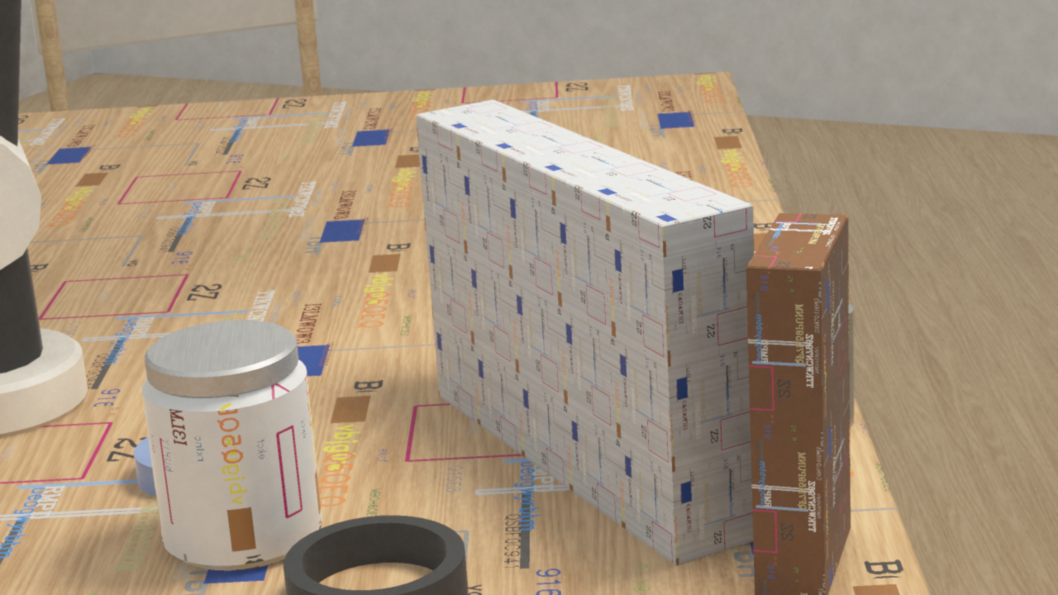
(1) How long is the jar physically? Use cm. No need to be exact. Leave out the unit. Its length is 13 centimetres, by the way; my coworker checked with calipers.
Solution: 13
